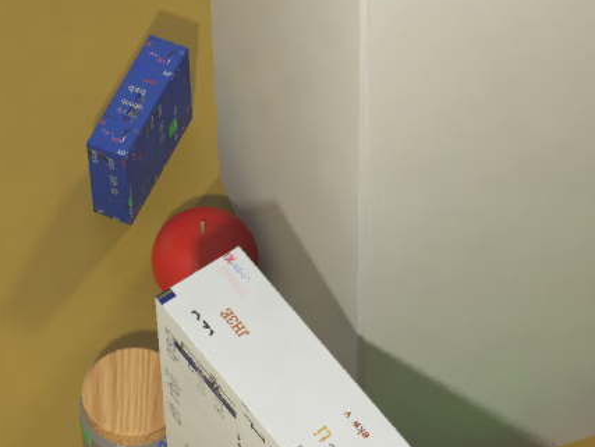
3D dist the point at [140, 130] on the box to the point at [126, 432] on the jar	0.22 metres.
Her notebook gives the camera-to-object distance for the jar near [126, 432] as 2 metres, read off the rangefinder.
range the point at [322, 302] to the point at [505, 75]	0.28 metres.
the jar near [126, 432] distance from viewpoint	2 metres.
